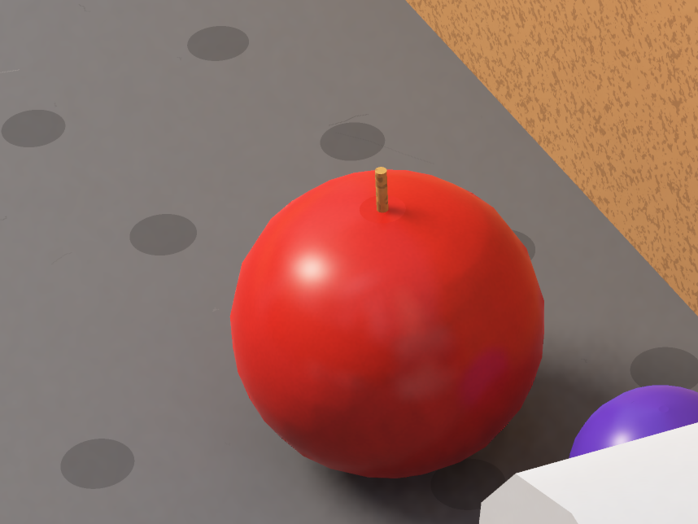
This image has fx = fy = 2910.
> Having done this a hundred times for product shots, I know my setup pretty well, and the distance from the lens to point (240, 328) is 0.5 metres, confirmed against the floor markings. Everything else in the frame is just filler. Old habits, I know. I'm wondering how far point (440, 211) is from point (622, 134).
0.071 metres
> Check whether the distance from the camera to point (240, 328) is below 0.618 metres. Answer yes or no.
yes
